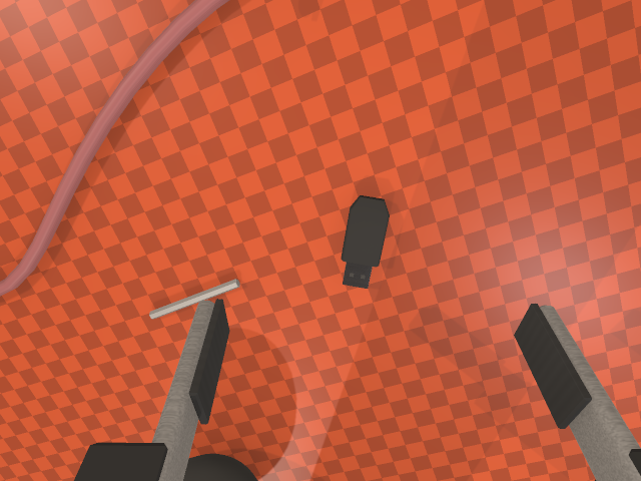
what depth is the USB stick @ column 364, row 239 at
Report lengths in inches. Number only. 6.6
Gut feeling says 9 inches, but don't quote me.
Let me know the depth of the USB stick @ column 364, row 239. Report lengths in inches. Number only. 6.6
